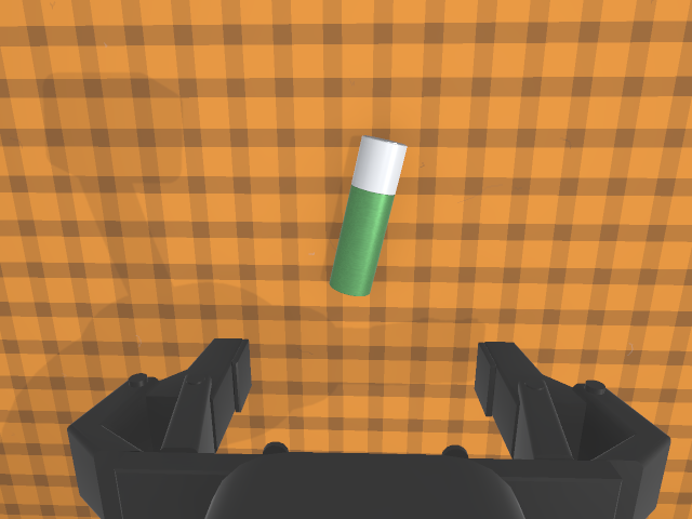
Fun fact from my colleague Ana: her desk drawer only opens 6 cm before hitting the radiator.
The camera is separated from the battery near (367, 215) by 15 cm.
